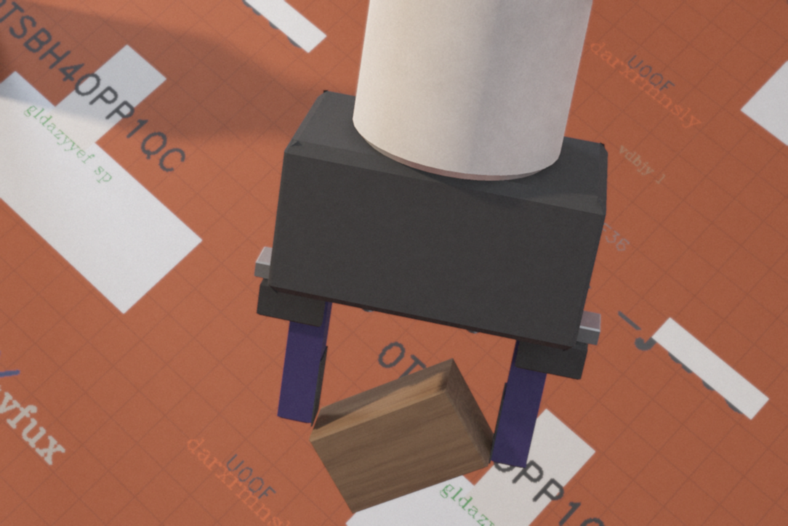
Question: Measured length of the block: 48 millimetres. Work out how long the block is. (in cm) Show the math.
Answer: Actual span = 4.8 cm (from the question)
So the length is 4.8 cm.
